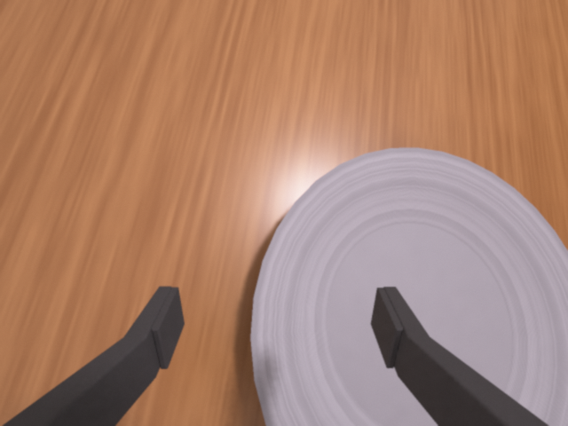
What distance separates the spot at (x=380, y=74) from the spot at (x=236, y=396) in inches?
10.8
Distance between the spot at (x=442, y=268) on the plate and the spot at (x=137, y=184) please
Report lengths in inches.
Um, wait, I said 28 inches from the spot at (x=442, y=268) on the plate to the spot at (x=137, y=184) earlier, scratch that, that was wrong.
8.9
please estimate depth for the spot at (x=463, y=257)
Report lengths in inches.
9.1
